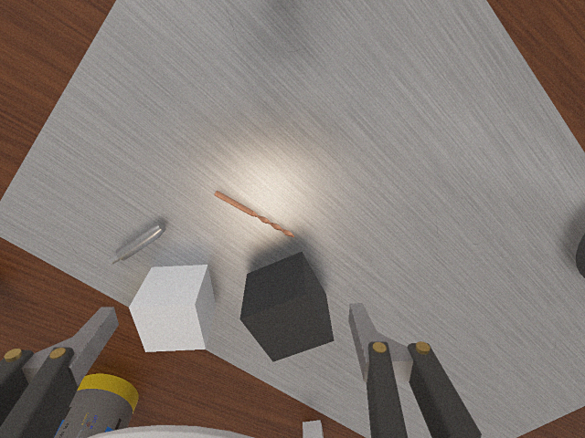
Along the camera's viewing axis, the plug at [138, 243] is 22.9 centimeters out.
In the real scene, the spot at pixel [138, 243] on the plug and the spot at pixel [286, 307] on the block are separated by 11.2 centimeters, point to point.
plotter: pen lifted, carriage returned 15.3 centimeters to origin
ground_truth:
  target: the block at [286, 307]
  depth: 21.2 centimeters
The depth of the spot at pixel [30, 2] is 17 centimeters.
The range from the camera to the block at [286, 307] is 21.2 centimeters.
